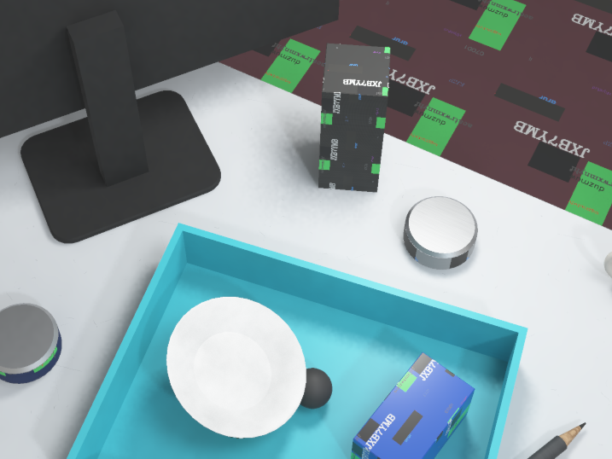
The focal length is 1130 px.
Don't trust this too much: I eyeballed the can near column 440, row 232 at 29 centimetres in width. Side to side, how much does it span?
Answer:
8 centimetres
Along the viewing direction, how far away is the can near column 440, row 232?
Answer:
131 centimetres
